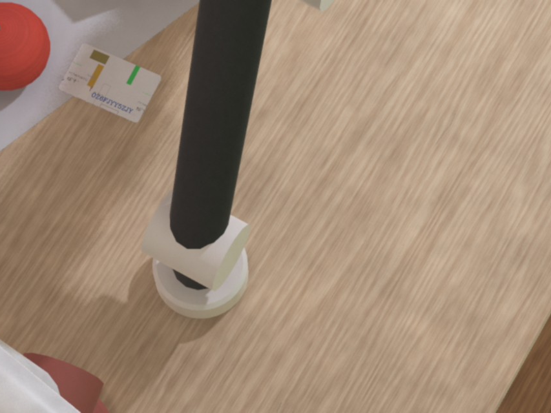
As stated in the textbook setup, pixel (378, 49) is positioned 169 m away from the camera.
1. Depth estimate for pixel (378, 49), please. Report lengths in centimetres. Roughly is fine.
It looks closer to 169 centimetres, so I'd double-check that 169 m.
